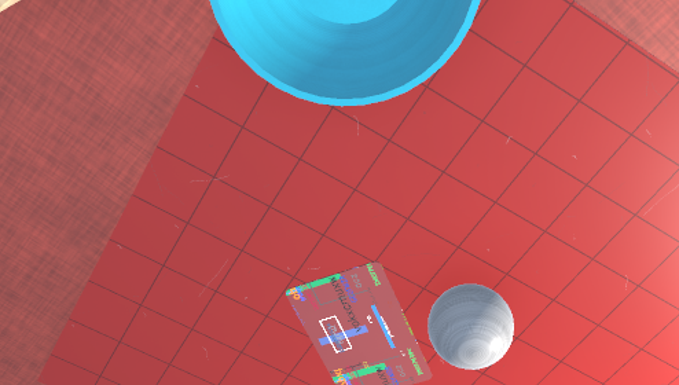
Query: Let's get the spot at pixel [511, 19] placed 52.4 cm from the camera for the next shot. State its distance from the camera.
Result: It's 31.2 cm away.
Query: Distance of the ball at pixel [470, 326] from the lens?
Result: Around 34.2 cm.
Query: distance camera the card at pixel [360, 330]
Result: It's roughly 39.4 cm from the lens.
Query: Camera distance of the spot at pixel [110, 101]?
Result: The depth is 34 cm.
